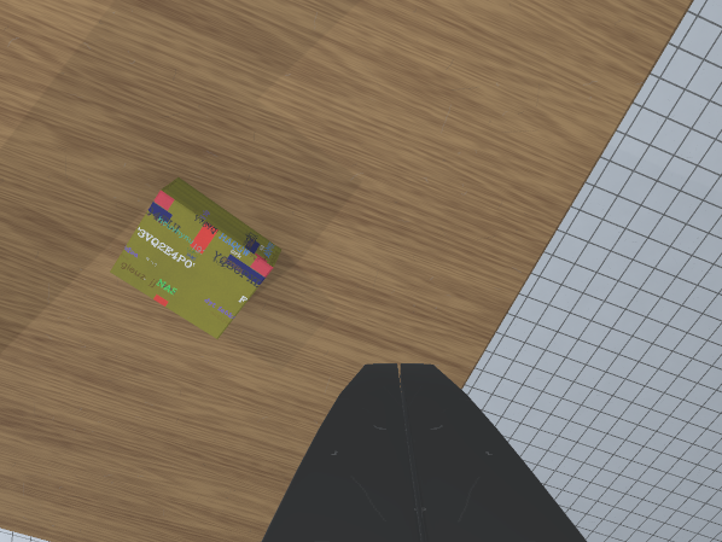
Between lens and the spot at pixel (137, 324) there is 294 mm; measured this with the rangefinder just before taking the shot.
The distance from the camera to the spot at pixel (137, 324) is 294 mm.
